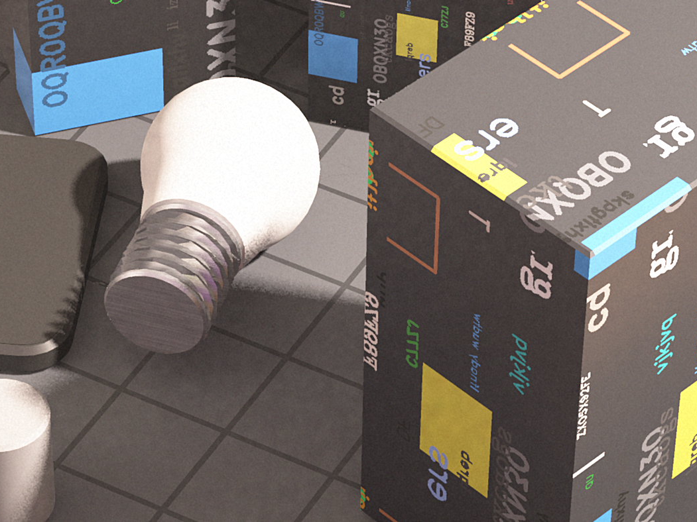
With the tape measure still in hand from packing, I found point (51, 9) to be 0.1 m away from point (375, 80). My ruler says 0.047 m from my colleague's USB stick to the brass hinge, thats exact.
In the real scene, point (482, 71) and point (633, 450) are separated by 0.106 m, point to point.
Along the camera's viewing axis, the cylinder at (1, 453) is 1.013 m out.
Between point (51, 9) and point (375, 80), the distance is 0.1 m.
